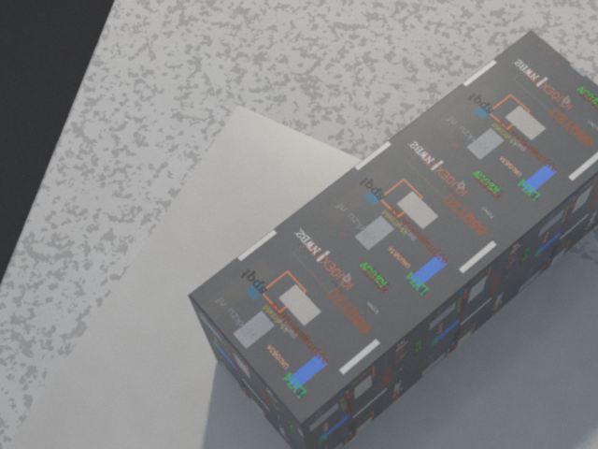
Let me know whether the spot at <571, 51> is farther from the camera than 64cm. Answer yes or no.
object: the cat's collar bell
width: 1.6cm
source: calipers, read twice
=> no
